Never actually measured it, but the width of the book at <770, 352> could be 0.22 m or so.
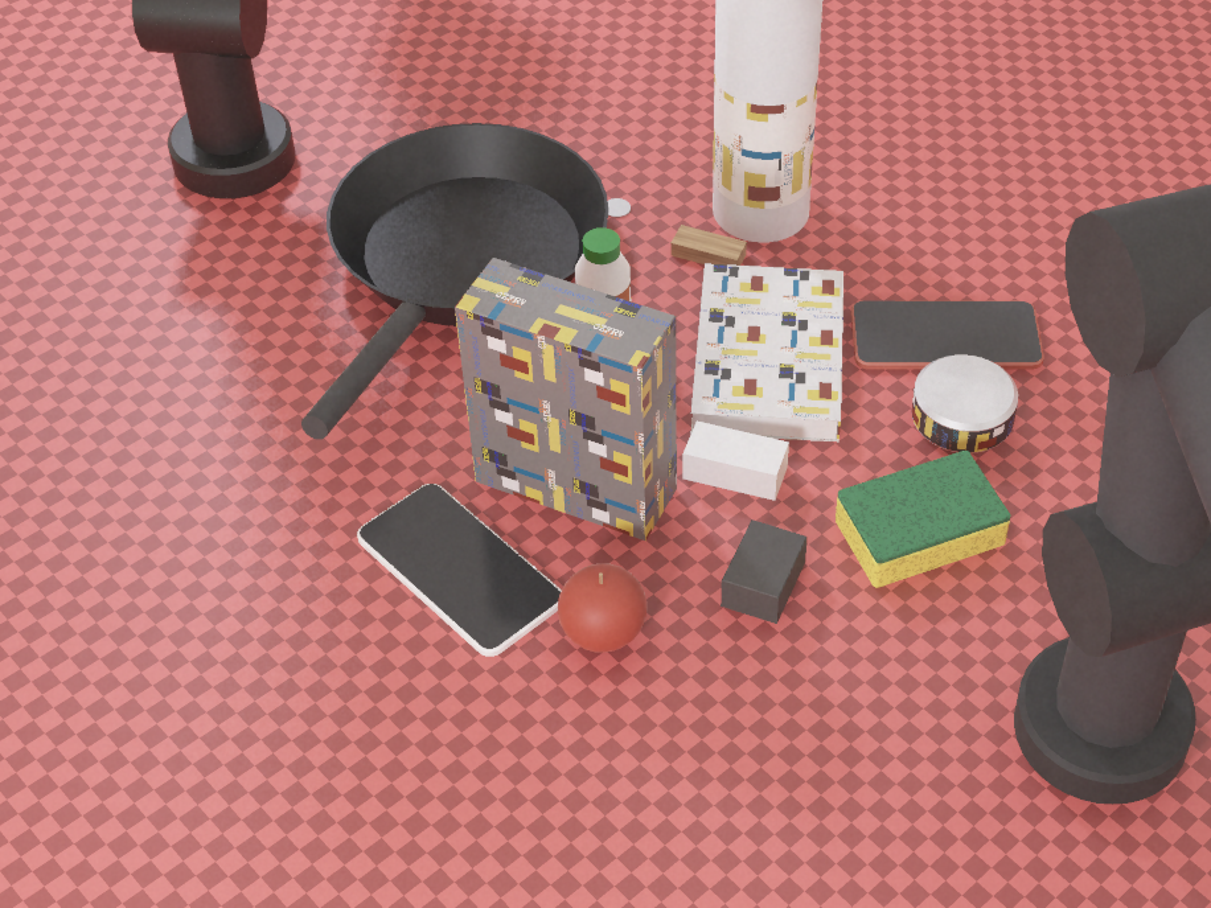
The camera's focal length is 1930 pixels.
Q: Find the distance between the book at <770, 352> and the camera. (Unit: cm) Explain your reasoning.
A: Actual size ≈ 11.9 cm
Endpoints: (697, 348), (841, 356)
Size in the image = sqrt((841 - 697)^2 + (356 - 348)^2) = 144 px
Depth = focal length * actual size / size in the image = 1930 * 11.9 / 144 = 159.5 cm
